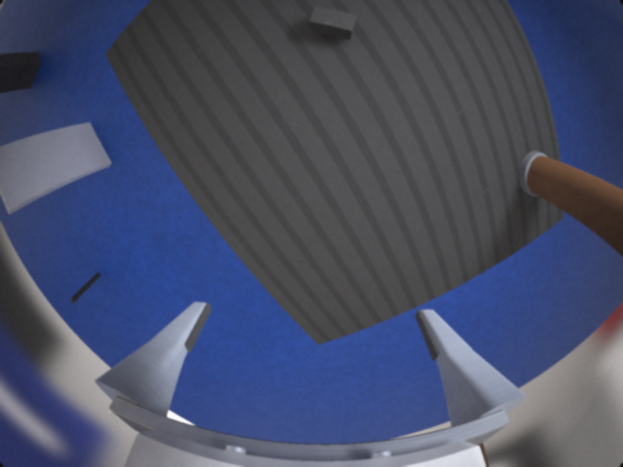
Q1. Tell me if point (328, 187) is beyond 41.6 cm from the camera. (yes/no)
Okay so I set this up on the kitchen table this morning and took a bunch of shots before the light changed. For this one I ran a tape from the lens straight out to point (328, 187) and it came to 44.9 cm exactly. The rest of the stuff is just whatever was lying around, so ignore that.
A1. Yes.

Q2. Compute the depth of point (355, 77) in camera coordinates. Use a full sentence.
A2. The camera is separated from point (355, 77) by 35.2 cm.

